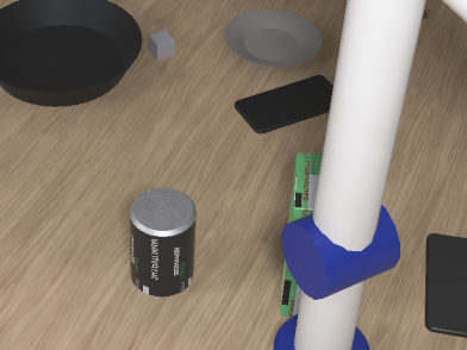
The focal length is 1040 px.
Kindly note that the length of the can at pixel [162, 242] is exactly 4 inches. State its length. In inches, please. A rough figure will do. 4 inches.
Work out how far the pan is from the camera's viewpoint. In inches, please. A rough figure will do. About 50 inches.
